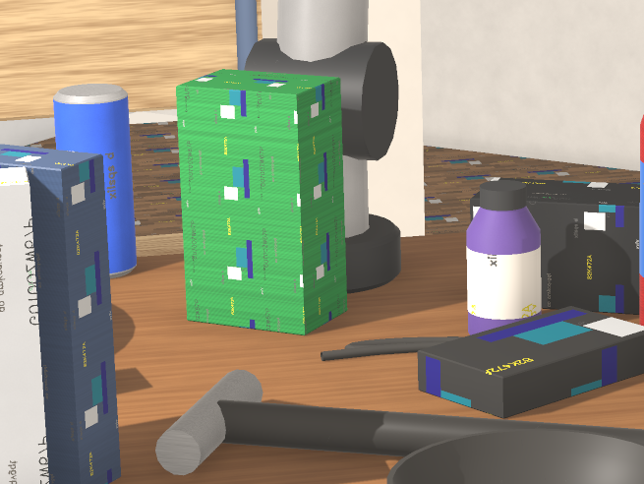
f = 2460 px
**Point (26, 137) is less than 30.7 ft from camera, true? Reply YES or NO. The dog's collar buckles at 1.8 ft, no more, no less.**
YES

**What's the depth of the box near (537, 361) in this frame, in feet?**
4.8

